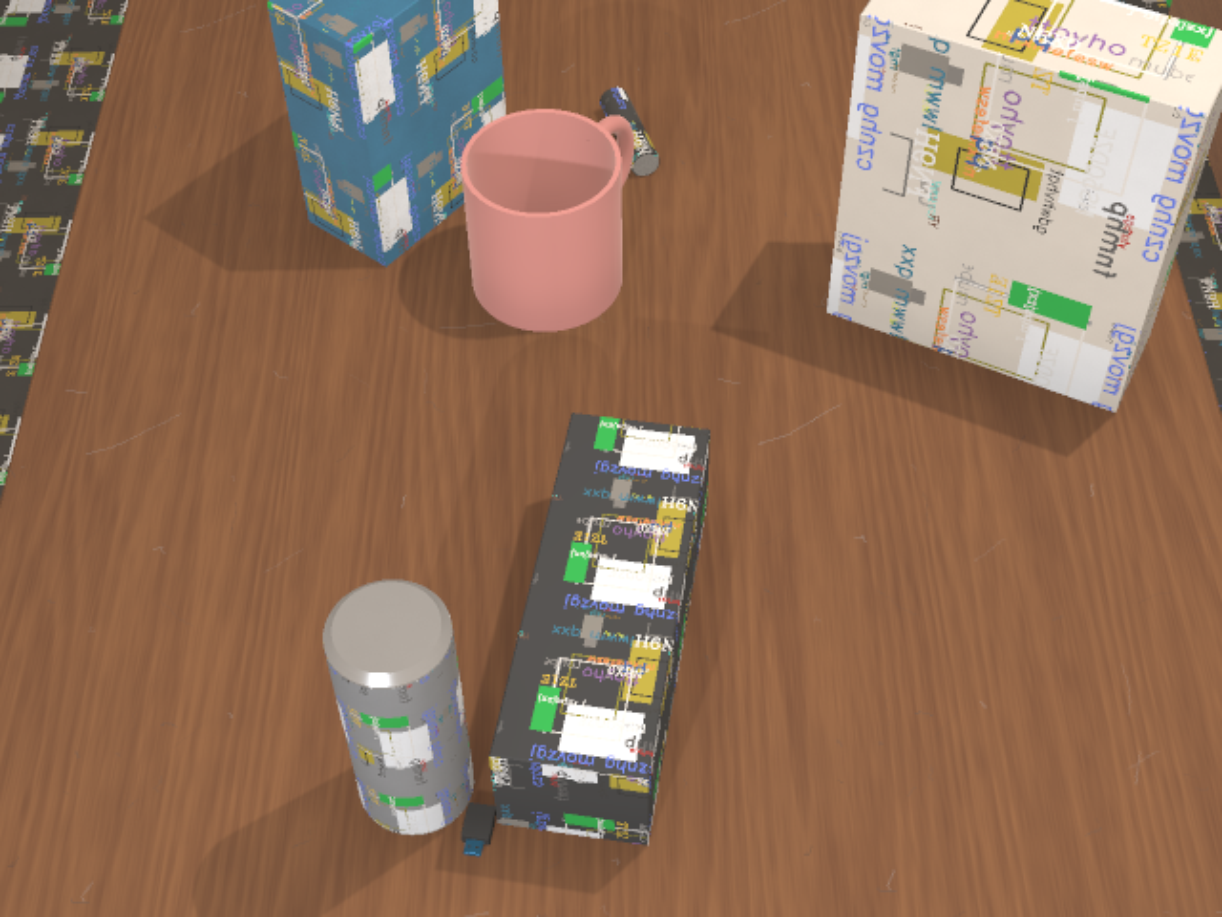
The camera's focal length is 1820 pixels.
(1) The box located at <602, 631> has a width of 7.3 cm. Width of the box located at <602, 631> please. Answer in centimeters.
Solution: 7.3 cm
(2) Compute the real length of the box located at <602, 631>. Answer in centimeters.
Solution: 20.4 cm.
